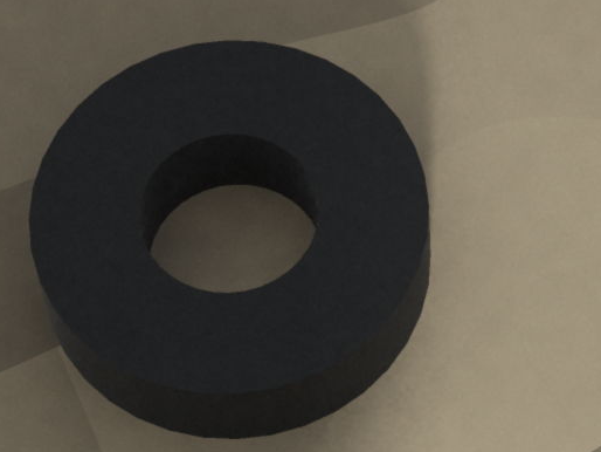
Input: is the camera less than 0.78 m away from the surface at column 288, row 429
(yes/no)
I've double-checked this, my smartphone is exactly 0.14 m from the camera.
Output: yes
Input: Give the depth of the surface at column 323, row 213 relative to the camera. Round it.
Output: 0.59 m
